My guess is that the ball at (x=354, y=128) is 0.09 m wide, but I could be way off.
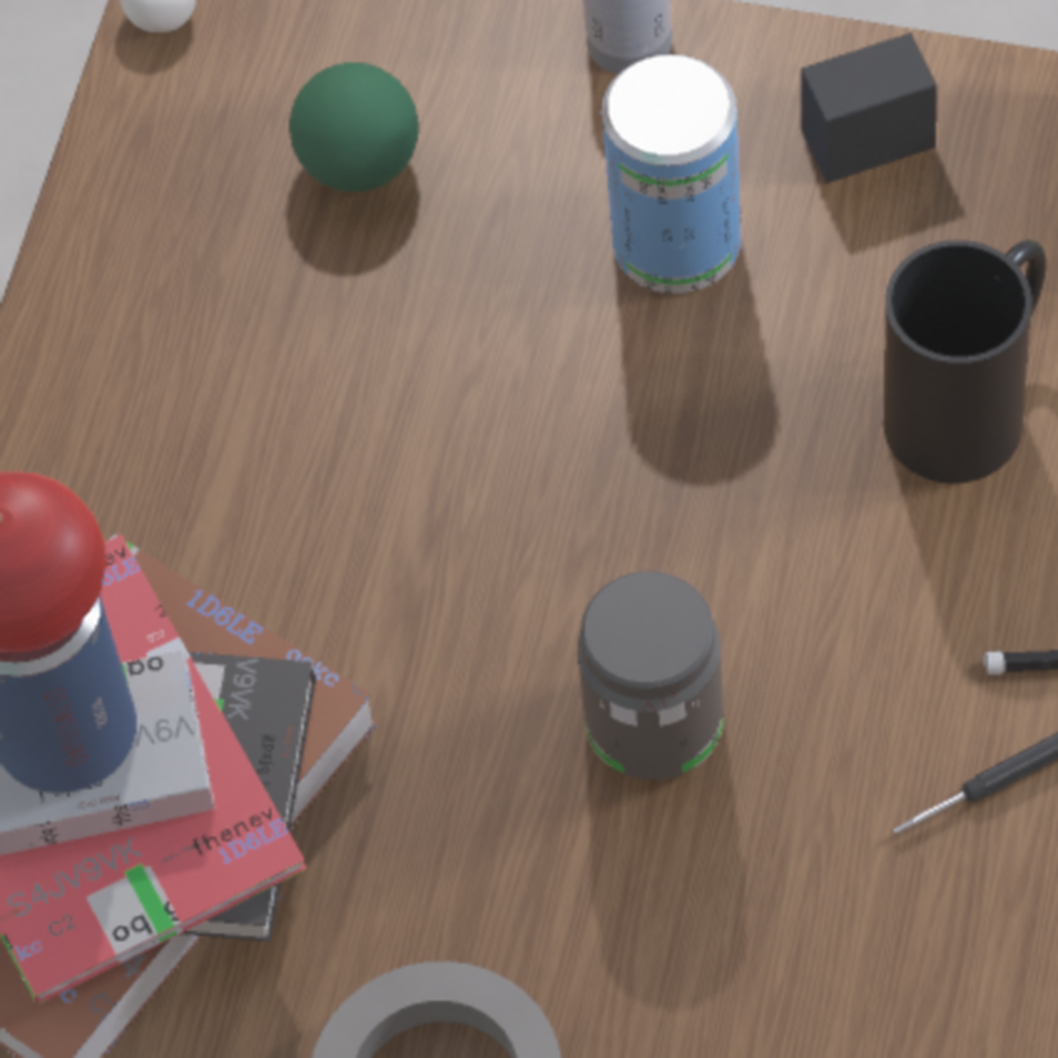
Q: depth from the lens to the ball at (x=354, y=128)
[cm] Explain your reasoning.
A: Physical size ≈ 6.4 cm
Edge pixels: (290, 126), (416, 126)
Size in the image = 416 - 290 = 126 px
Focal length ≈ 4180 px
Depth = focal length * physical size / size in the image = 4180 * 6.4 / 126 = 212.3 cm
